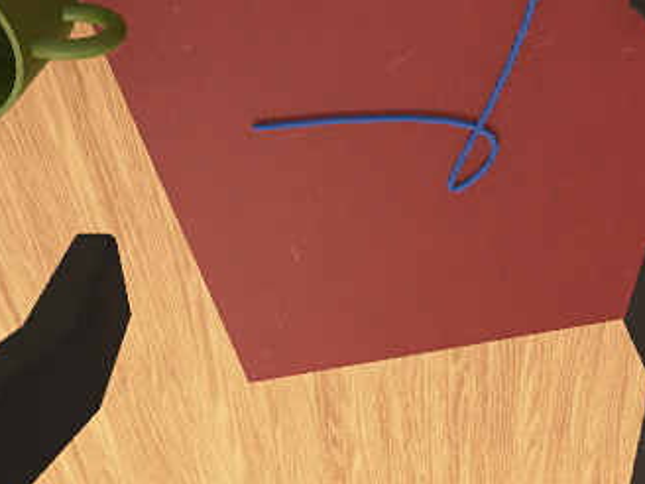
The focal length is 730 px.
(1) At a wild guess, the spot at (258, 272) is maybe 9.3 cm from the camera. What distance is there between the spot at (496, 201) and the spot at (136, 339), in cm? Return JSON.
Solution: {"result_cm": 27.5}
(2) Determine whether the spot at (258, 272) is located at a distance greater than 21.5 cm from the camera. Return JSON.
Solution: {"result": true}
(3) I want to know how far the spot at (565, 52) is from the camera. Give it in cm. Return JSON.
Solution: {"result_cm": 40.5}
